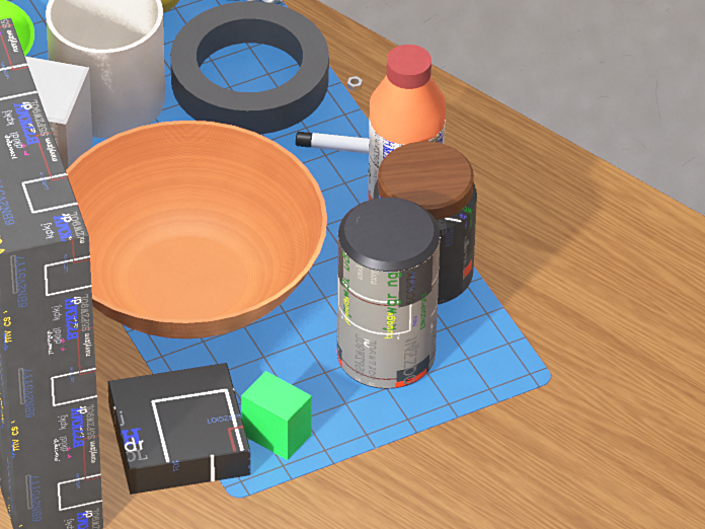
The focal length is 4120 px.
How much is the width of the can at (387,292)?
I'd put it at 0.07 m.
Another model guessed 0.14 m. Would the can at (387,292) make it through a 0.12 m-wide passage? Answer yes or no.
yes
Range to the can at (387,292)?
2.66 m, roughly.
